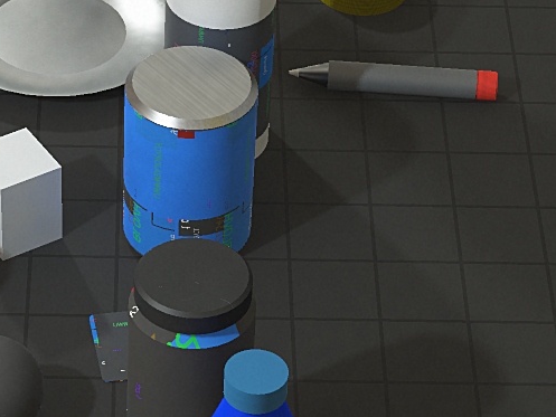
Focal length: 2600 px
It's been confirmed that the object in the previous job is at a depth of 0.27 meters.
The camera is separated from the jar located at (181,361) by 1.26 meters.
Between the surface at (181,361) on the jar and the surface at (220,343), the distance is 0.02 meters.
